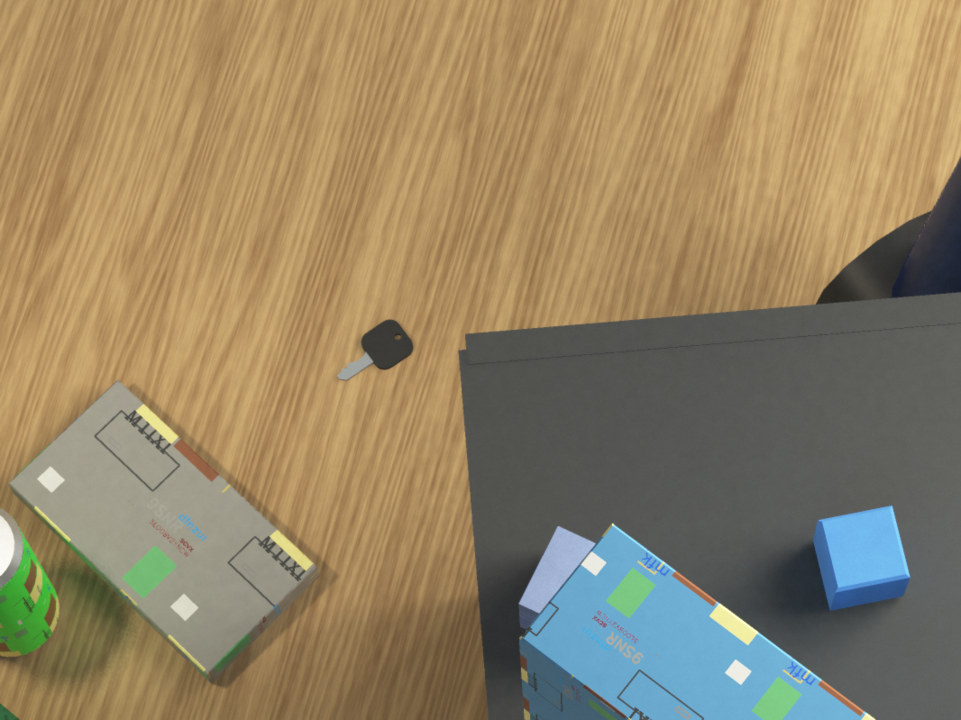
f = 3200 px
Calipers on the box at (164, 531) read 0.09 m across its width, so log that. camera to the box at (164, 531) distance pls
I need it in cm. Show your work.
True size ≈ 9.0 cm (from the question)
Endpoints: (110, 585), (217, 473)
Size in pixels = √((217 - 110)² + (585 - 473)²) = 155 px
Depth = focal length × true size / size in pixels = 3200 × 9.0 / 155 = 185.8 cm
